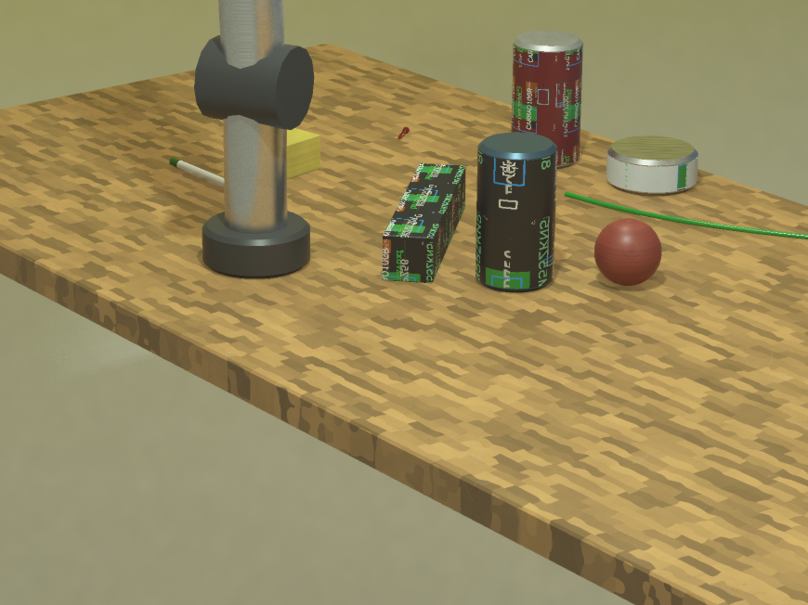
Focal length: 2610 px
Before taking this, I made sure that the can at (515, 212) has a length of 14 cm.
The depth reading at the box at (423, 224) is 235 cm.
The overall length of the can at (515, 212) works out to 14 cm.
